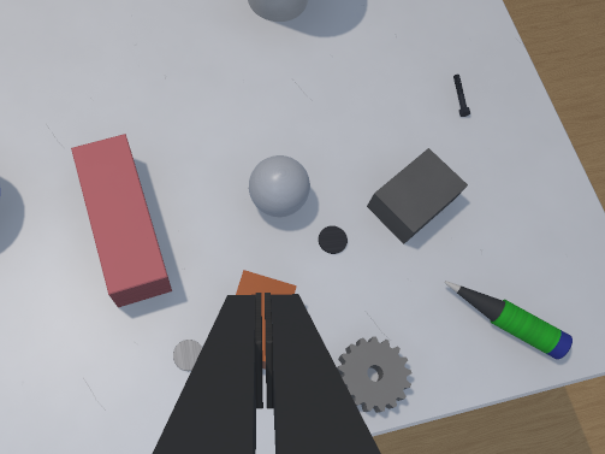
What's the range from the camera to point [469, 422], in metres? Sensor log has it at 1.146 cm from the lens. It looks closer to 1.146 m, so I'd double-check that 1.146 cm.
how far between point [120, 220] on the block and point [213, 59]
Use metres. 0.168 m.
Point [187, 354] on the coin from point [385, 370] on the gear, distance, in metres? 0.129 m.
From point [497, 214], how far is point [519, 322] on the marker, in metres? 0.086 m.
